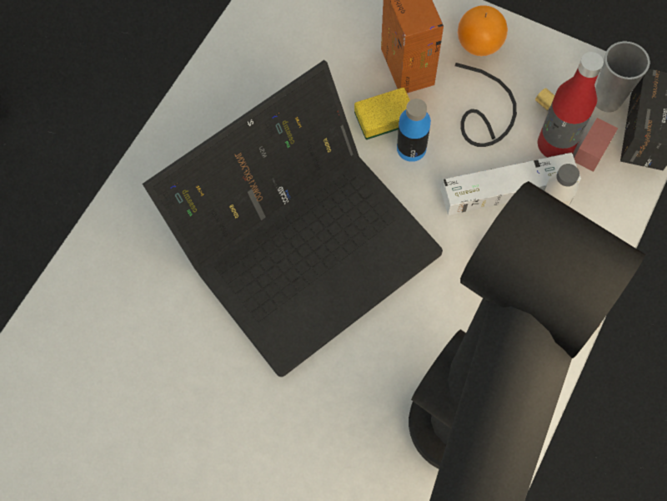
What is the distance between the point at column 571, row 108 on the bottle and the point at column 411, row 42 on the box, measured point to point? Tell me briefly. About 0.25 m.
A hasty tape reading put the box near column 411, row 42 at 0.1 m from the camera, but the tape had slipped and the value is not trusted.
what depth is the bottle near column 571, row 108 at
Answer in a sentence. It's about 1.28 m away.
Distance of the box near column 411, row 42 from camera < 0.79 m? no
